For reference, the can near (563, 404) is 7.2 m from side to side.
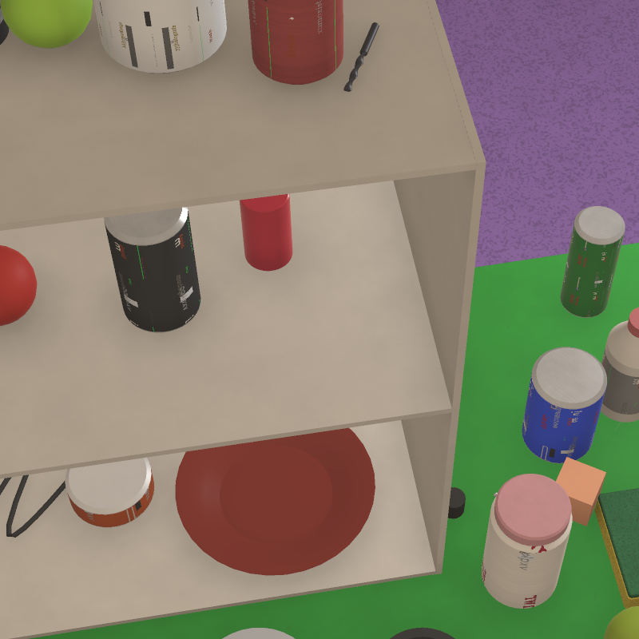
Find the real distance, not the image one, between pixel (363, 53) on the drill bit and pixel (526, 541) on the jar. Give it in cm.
49.2 cm

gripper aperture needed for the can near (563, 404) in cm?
I think there's been a mix-up: it looks like 7.2 cm, not 7.2 m.

